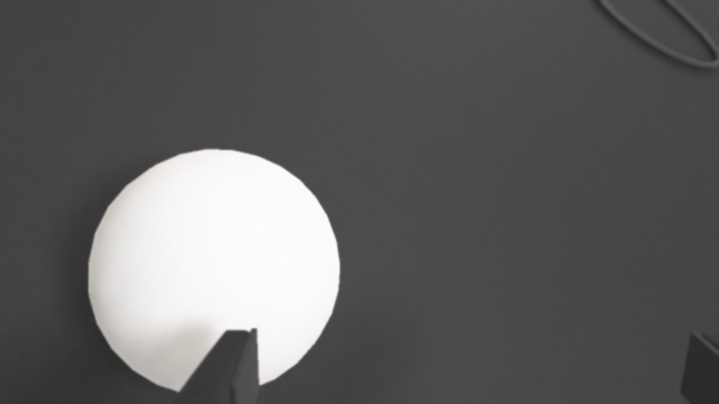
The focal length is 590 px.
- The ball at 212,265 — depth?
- 13.1 cm
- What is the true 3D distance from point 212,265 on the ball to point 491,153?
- 16.9 cm
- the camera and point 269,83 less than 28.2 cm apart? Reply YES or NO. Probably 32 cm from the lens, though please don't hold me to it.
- YES
